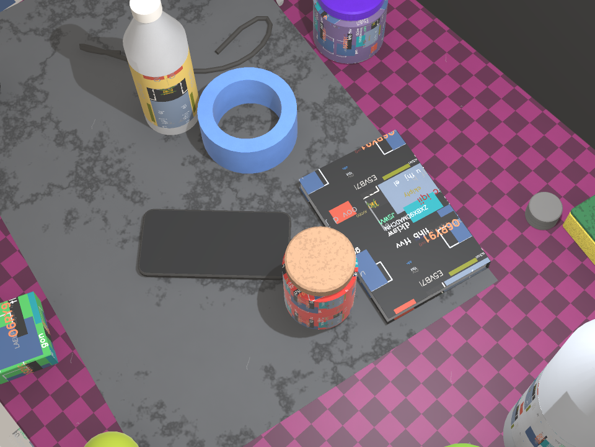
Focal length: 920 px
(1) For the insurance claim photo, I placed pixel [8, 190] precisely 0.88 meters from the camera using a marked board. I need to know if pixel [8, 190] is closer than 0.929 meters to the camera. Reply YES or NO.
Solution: YES
